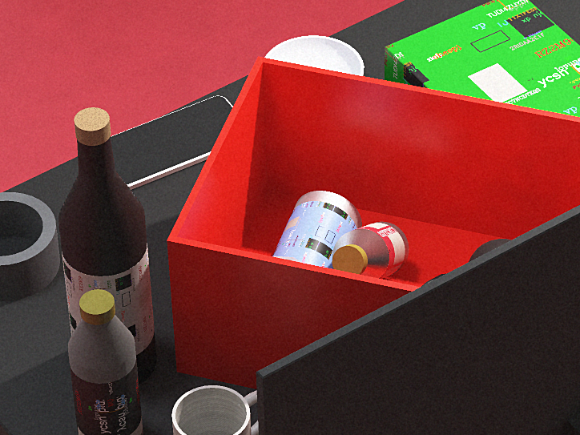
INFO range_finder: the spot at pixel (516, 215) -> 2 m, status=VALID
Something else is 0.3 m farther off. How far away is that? 2.3 m.
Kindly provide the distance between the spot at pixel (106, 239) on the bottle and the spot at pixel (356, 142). 0.3 m.
